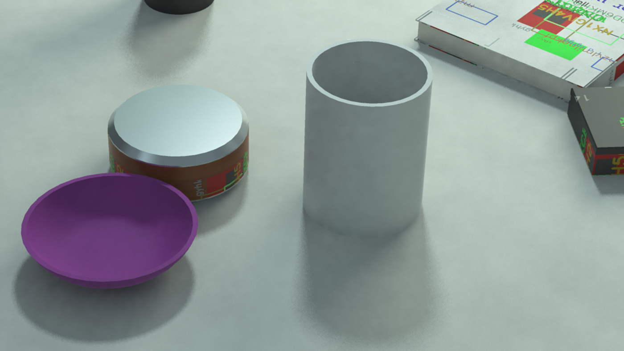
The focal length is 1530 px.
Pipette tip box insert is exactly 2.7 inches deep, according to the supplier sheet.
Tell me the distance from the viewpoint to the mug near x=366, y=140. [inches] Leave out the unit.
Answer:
33.3
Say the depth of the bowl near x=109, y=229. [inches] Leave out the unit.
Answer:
34.7
